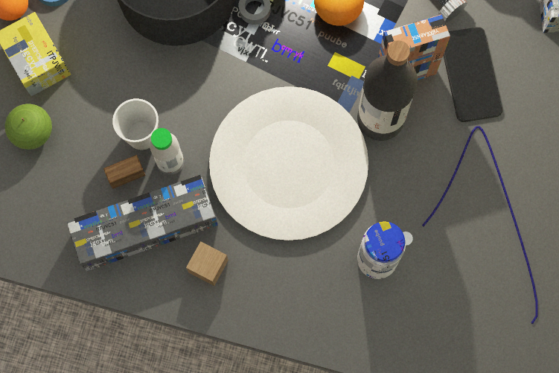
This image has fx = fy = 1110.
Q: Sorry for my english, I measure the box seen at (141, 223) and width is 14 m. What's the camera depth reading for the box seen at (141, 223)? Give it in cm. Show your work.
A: 14 m can't be right, so I'll go by the picture.
True size ~ 8.1 cm
Opposite edges: (133, 198), (150, 248)
Apparent size = sqrt((150 - 133)**2 + (248 - 198)**2) = 53 px
Distance = focal length * true size / apparent size = 1110 * 8.1 / 53 = 169.6 cm
